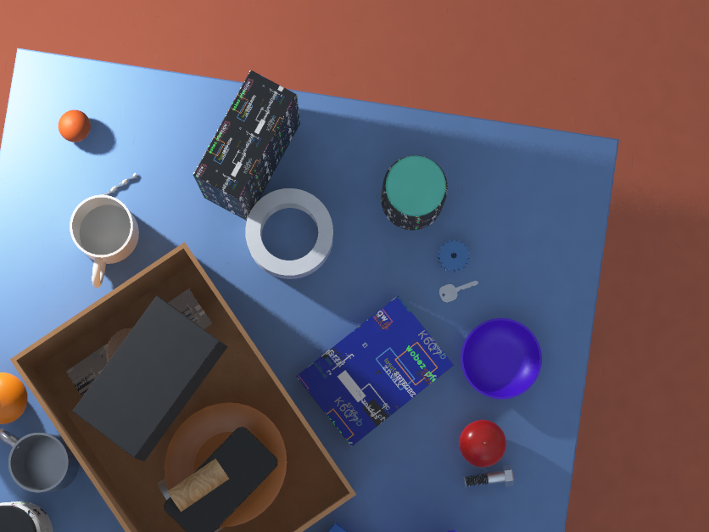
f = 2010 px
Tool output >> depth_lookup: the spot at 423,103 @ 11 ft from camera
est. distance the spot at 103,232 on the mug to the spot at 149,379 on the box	0.9 ft.
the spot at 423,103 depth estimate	11 ft.
